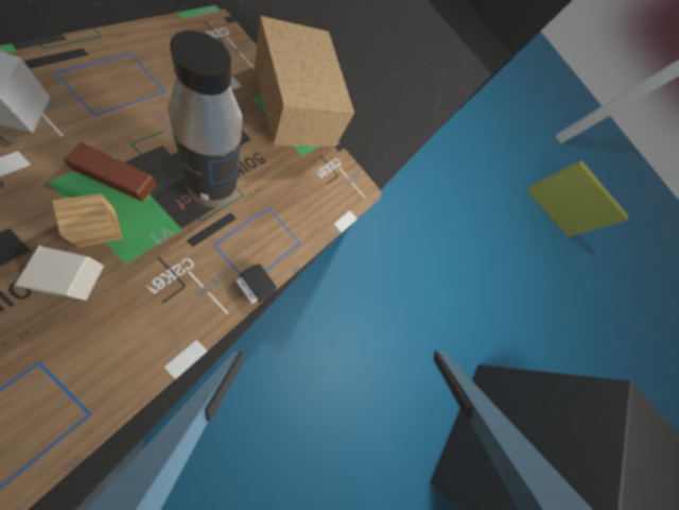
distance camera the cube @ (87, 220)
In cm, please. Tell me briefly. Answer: Estimated at 19.9 cm.
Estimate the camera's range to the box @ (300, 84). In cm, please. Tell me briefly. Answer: About 27.5 cm from the camera.
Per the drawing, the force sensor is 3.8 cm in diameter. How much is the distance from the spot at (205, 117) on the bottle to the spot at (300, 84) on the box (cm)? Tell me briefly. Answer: Around 15.1 cm, point to point.
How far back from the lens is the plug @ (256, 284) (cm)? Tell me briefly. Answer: 24.9 cm.
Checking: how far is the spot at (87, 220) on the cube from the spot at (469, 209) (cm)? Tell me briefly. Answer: Close to 181.9 cm.
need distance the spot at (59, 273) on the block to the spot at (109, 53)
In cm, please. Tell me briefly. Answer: Just about 23.6 cm.
